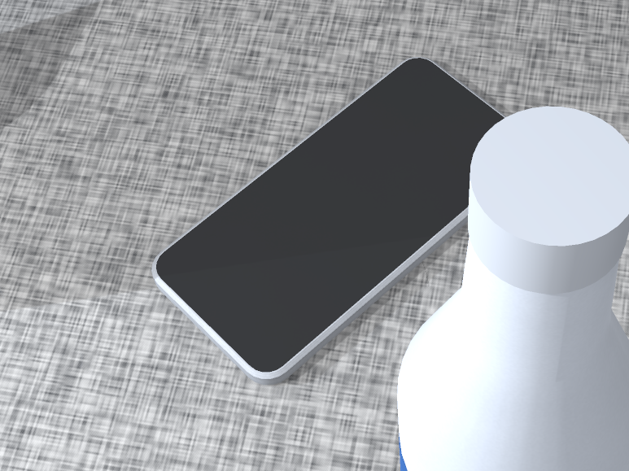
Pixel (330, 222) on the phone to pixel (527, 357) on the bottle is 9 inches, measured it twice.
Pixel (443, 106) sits 19 inches from the camera.
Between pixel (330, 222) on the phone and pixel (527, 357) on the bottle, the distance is 9 inches.
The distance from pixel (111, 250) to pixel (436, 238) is 5 inches.
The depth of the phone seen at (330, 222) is 18 inches.
